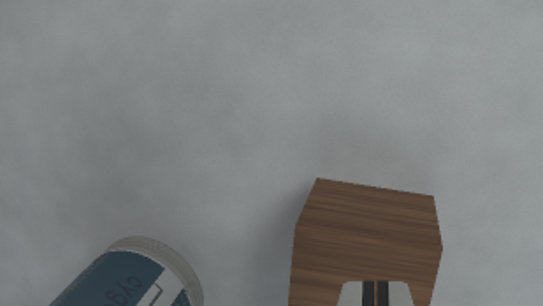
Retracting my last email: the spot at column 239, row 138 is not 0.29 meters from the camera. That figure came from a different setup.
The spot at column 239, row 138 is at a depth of 0.23 meters.
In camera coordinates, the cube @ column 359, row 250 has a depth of 0.175 meters.
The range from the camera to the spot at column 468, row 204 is 0.214 meters.
